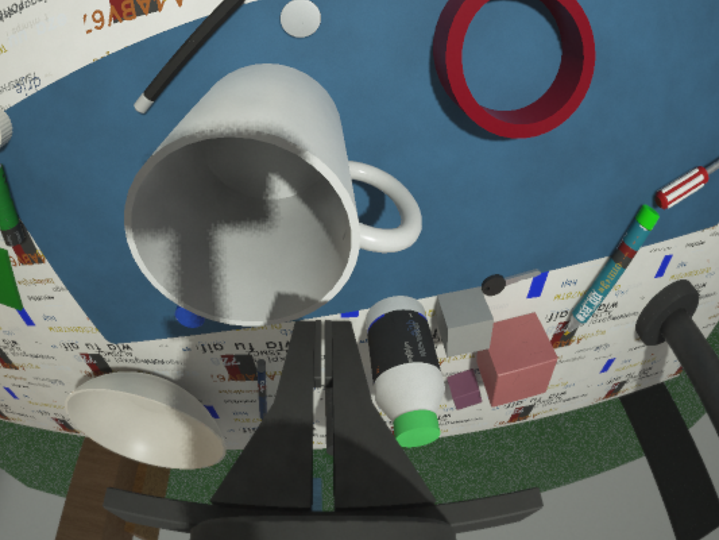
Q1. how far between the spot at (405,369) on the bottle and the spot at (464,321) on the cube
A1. Around 63 mm.

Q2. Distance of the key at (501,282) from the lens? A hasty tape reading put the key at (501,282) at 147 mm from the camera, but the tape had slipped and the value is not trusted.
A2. That's 308 mm.

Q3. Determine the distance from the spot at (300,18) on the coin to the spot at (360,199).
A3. My estimate is 118 mm.

